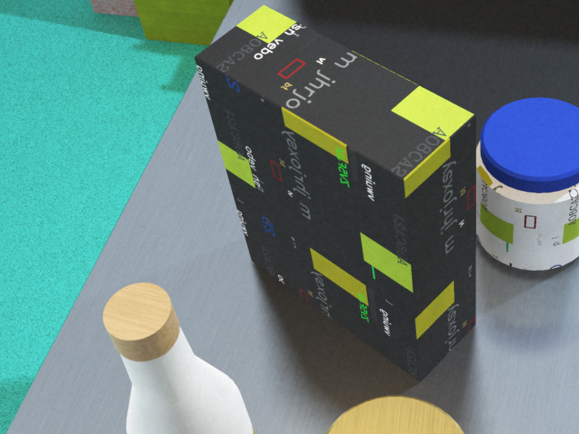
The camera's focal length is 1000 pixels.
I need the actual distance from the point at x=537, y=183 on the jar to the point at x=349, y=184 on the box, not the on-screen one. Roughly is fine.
~6 in
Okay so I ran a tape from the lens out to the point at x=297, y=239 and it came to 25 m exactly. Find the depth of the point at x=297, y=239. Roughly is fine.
25 m can't be right. It looks like about 25 in.
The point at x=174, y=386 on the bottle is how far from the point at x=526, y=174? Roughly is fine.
Roughly 11 in.
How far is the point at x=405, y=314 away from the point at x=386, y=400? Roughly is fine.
Just about 4 in.
